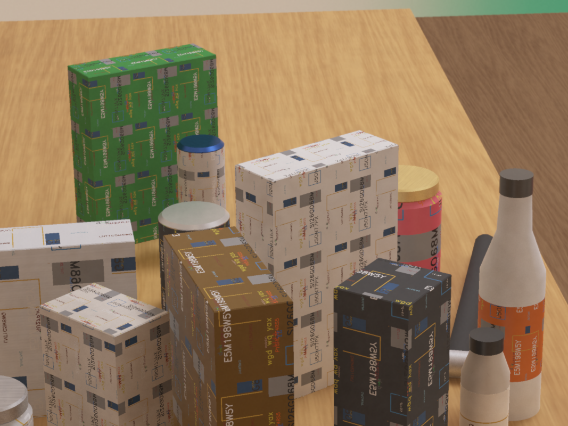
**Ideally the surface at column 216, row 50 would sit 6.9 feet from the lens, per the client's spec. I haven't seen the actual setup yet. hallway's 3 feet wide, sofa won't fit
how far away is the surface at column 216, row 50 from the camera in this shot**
9 feet

